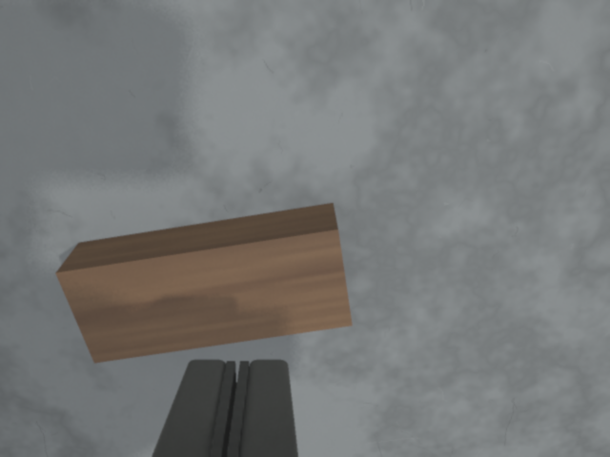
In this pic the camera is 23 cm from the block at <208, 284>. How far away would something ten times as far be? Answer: 230 cm
